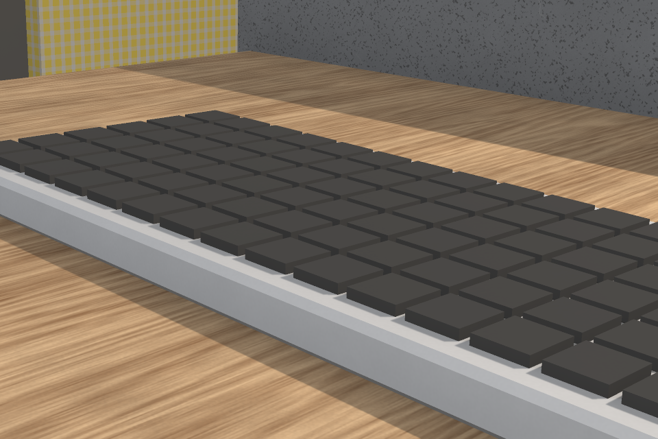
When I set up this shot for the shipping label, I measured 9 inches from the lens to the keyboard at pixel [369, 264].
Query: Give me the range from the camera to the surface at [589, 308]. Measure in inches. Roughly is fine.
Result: 8 inches.
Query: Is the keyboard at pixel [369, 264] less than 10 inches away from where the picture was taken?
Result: Yes.
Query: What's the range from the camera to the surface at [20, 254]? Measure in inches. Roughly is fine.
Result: The depth is 10 inches.
